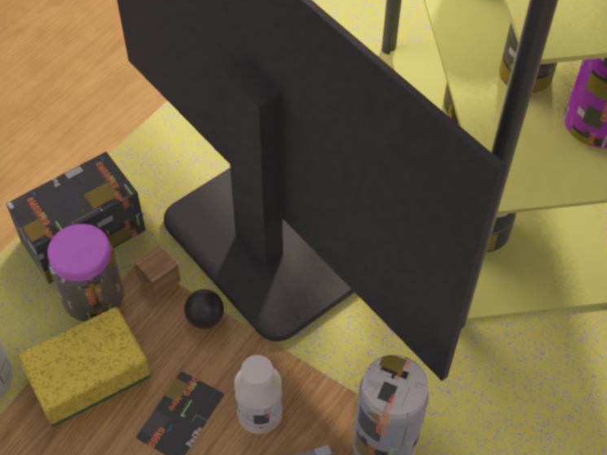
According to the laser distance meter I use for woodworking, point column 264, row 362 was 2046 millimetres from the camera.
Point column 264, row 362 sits 2046 millimetres from the camera.
